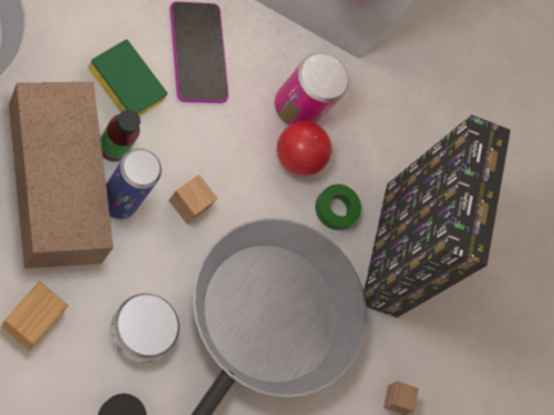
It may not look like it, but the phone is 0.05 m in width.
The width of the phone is 0.05 m.
